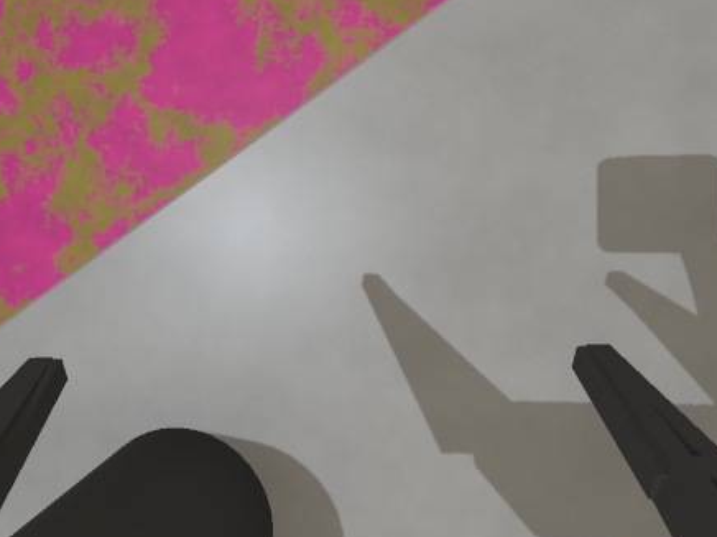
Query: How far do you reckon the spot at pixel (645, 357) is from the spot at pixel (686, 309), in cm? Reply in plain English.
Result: Measured in 3D, the distance from the spot at pixel (645, 357) to the spot at pixel (686, 309) is 2.5 cm.
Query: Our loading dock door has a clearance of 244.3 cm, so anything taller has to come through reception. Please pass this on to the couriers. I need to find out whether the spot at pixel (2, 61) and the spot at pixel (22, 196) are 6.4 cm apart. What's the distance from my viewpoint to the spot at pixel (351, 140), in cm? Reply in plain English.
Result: Measured from the camera, the spot at pixel (351, 140) is 24.6 cm away.
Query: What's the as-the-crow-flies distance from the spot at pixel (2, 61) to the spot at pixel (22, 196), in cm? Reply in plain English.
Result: The 3D distance between the spot at pixel (2, 61) and the spot at pixel (22, 196) comes to 27.1 cm.
